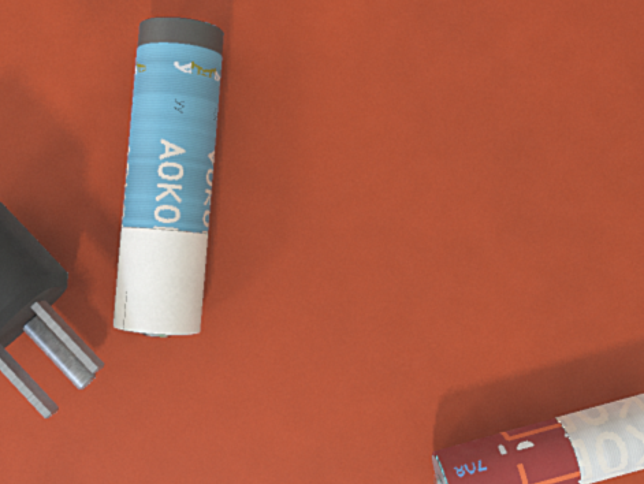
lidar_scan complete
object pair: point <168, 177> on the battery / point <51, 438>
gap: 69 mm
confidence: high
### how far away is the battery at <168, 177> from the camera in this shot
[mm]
176

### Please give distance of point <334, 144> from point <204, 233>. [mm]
39

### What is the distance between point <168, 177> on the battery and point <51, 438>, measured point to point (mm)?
69

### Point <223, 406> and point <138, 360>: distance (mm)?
23

